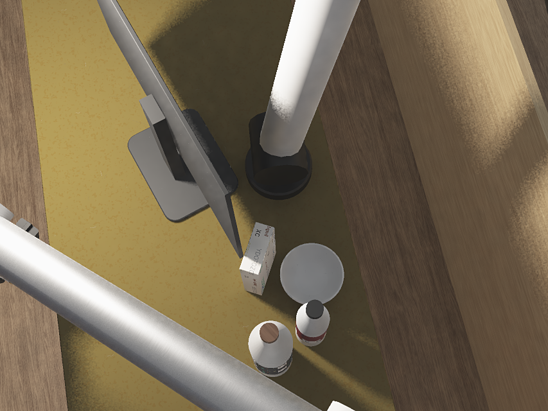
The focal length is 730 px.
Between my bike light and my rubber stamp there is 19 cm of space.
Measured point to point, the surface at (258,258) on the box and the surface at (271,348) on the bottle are 18 cm apart.
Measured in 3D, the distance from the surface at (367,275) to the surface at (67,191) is 93 cm.
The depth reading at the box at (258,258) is 129 cm.
